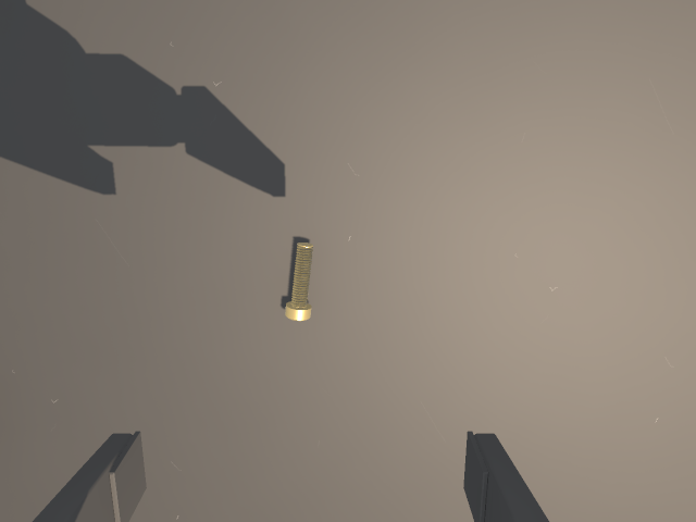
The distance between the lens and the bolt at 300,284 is 12.8 inches.
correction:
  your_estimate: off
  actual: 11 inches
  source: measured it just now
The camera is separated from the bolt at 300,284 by 11 inches.
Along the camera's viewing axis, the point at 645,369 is 11.7 inches out.
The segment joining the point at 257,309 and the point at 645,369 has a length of 8.3 inches.
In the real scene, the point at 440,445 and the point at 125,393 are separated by 7 inches, point to point.
